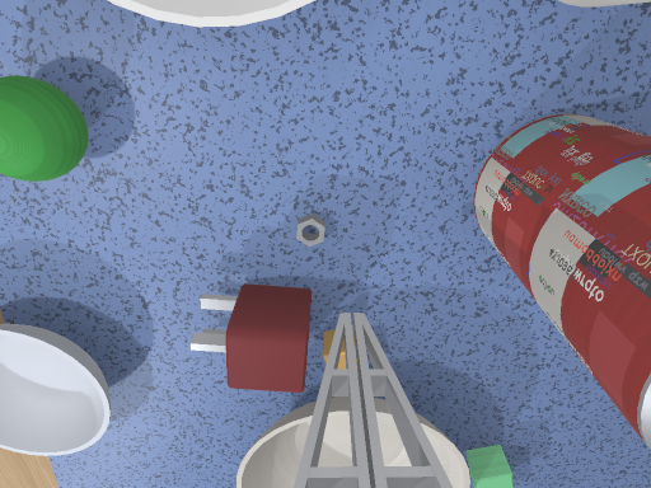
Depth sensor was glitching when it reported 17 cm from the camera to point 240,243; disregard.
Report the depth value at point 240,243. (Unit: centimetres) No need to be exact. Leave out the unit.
20

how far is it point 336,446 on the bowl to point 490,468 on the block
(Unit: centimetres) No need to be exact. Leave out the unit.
10

